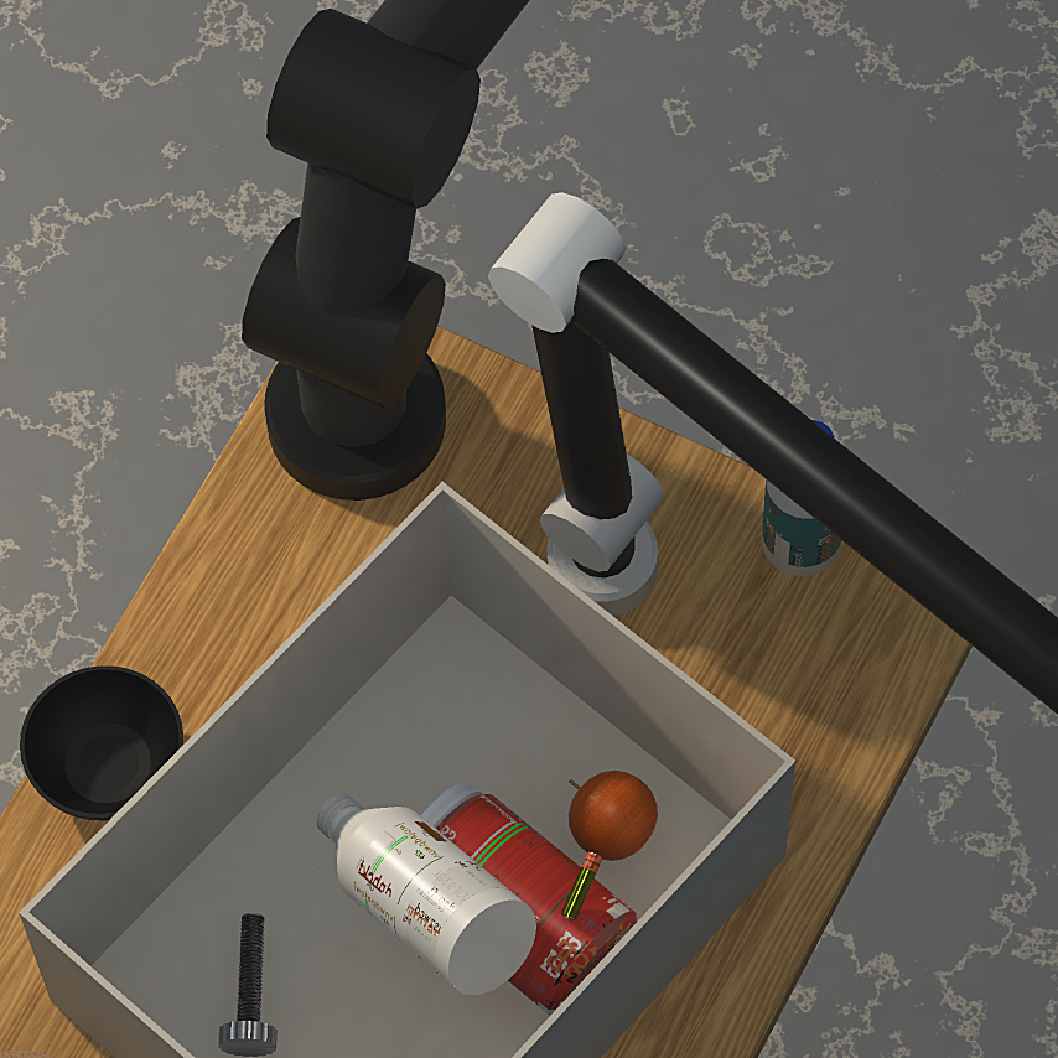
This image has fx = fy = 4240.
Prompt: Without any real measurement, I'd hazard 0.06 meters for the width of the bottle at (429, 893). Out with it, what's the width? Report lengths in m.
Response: 0.07

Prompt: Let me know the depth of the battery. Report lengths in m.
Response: 2.72

